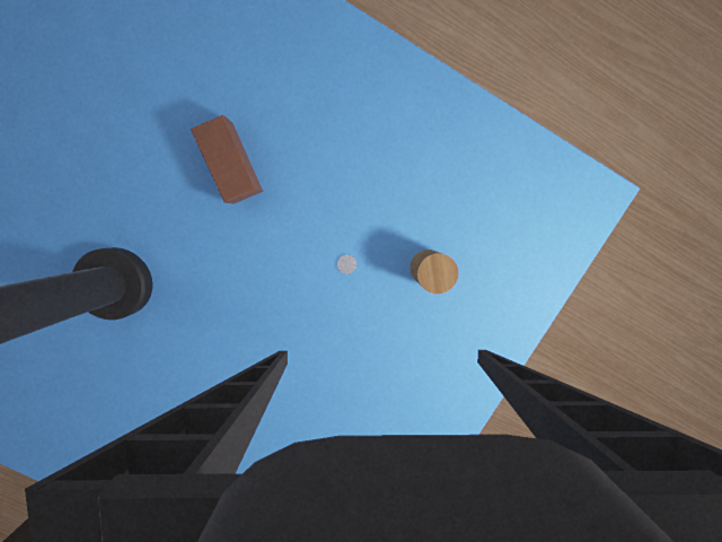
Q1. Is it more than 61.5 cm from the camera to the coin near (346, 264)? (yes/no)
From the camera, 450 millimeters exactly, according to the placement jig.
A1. No

